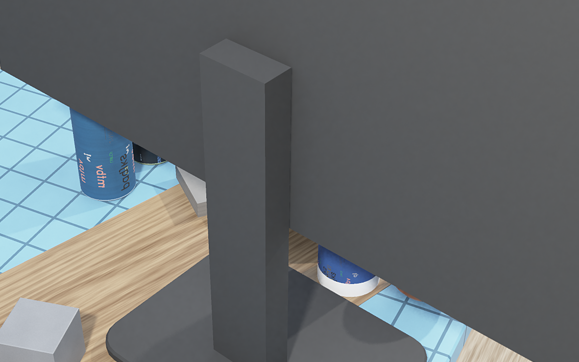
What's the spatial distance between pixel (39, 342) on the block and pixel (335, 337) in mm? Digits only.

232

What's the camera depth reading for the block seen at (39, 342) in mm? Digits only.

770

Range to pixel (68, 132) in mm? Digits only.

1075

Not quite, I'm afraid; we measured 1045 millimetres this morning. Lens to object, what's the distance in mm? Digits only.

1045

